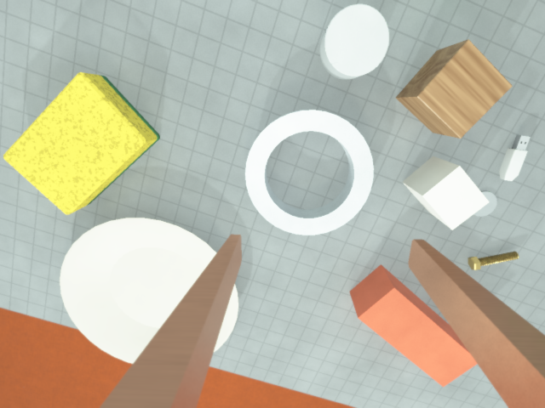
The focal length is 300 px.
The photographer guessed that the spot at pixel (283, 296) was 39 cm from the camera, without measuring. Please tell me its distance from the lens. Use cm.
31.9 cm
